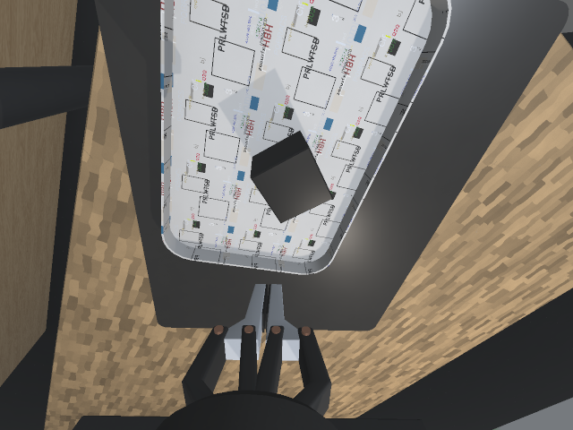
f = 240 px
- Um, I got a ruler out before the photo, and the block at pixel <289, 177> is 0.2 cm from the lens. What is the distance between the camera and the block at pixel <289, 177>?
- 0.2 cm can't be right. It looks like about 0.2 m.
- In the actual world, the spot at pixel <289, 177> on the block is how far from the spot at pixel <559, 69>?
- 0.28 m.
